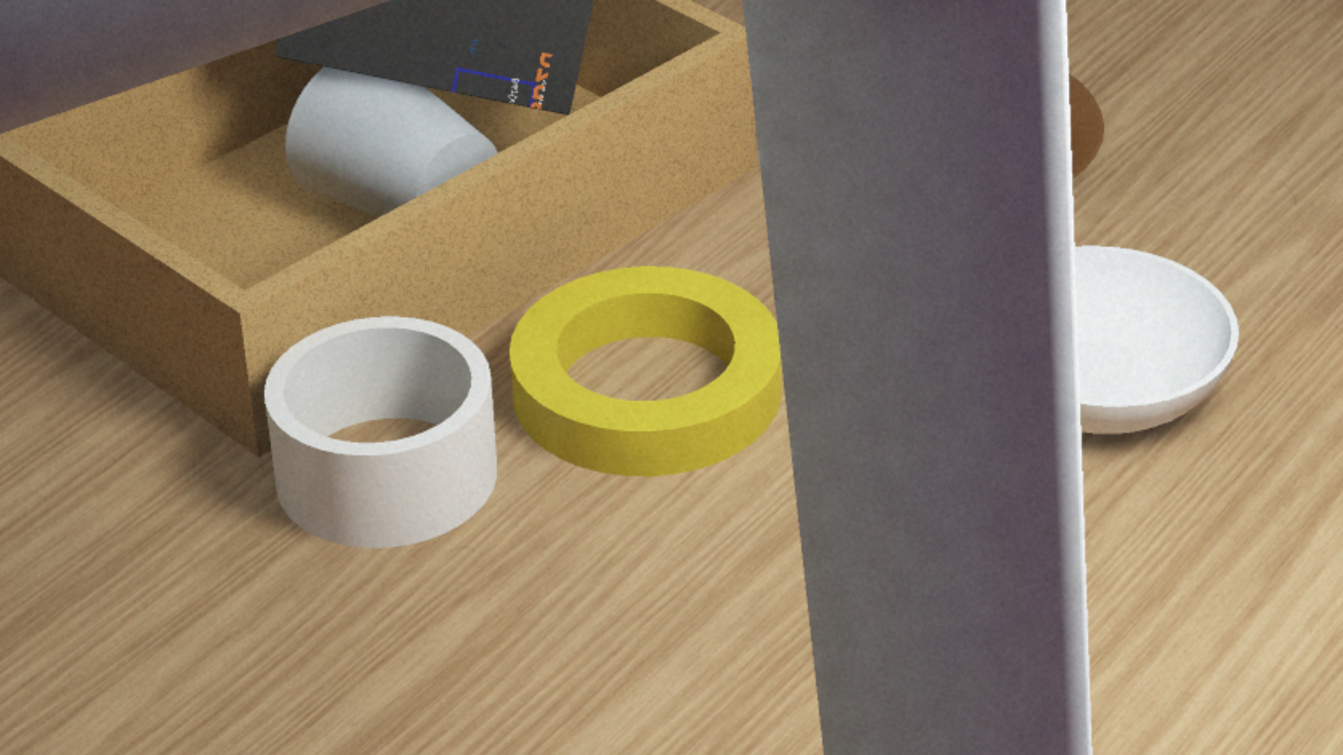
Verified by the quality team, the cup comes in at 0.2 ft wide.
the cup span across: 0.2 ft
